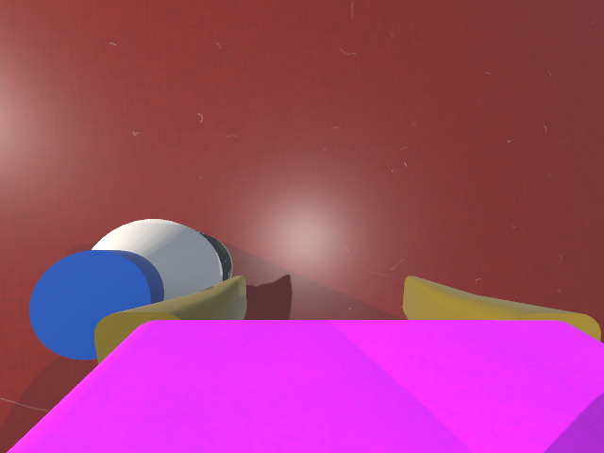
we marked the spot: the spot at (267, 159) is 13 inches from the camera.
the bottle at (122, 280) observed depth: 4 inches.
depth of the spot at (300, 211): 13.1 inches.
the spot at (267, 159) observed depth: 13 inches.
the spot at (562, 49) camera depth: 17.3 inches.
